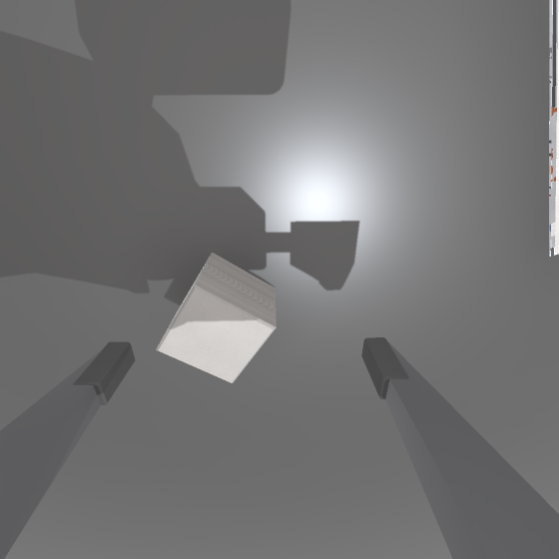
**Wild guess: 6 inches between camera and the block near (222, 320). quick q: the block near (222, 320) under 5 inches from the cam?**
yes

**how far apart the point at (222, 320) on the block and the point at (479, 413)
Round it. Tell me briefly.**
I get 8 inches.

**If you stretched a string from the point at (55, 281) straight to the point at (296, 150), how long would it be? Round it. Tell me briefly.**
The distance is about 5 inches.

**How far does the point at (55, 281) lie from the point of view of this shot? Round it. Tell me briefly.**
Roughly 5 inches from the viewpoint.

